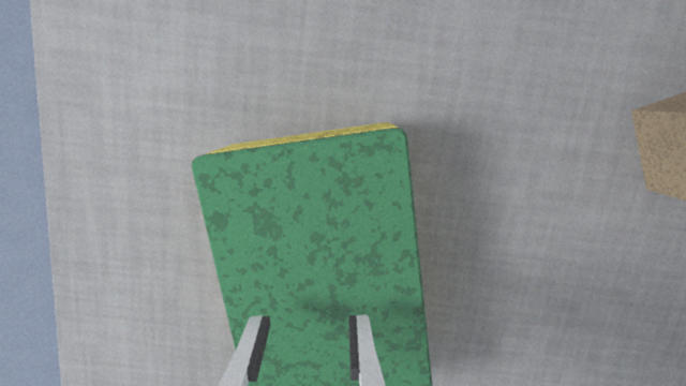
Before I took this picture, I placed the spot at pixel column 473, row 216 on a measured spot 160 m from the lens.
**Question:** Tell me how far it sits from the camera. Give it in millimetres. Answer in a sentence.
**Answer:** That 160 m doesn't fit this picture. I'd estimate 163 mm.

